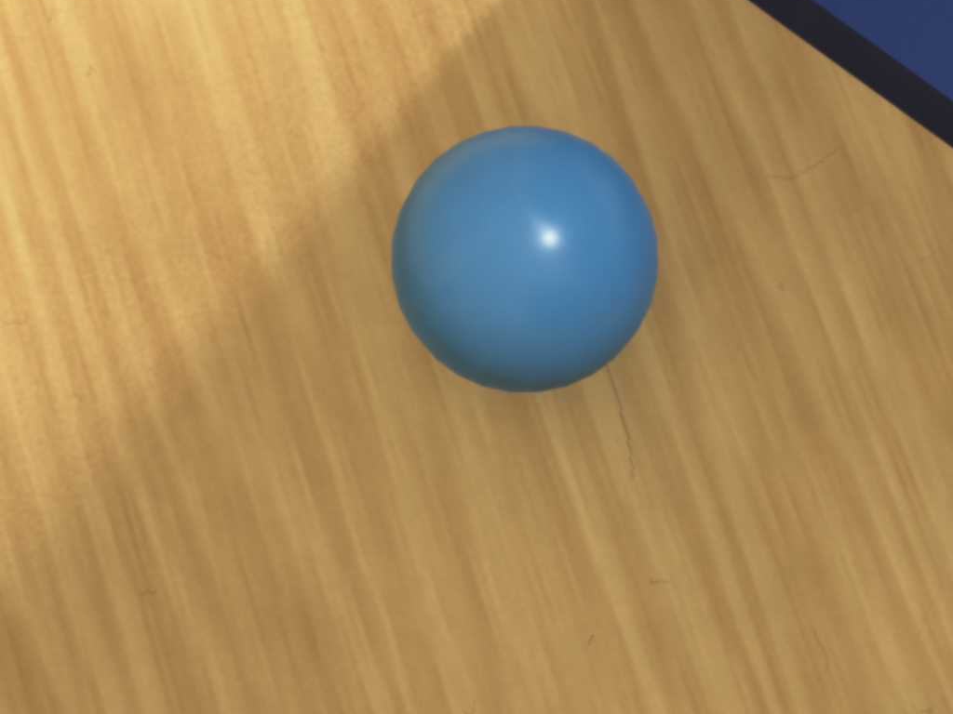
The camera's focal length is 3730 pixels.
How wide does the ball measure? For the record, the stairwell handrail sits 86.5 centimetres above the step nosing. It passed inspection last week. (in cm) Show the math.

Depth ≈ 58.8 cm
Endpoints: (391, 259), (657, 259)
Size in pixels = 657 - 391 = 266 px
Physical size = depth · size in pixels / focal length = 58.8 · 266 / 3730 = 4.2 cm
